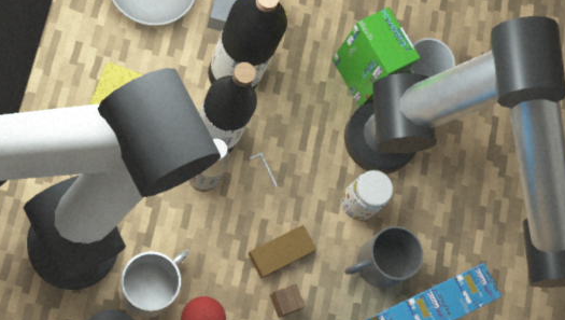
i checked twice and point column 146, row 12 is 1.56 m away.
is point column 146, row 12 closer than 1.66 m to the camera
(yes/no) Yes
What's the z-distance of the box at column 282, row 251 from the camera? 1.49 m
